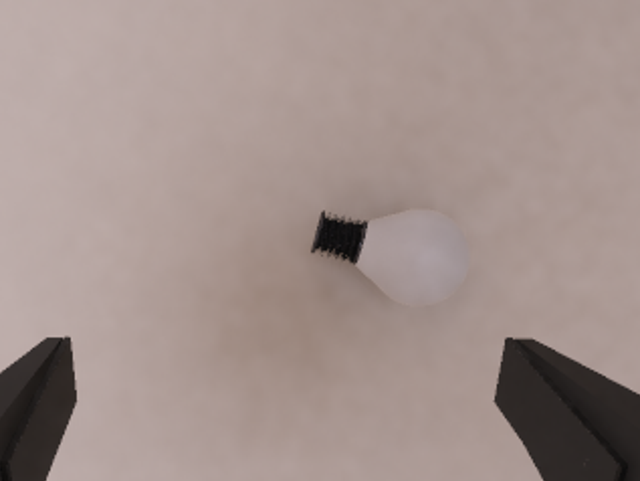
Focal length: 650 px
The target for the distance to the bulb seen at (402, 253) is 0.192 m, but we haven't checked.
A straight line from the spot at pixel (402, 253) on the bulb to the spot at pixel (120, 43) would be 0.117 m long.
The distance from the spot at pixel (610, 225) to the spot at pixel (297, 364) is 0.106 m.
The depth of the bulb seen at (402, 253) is 0.19 m.
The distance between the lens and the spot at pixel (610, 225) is 0.22 m.
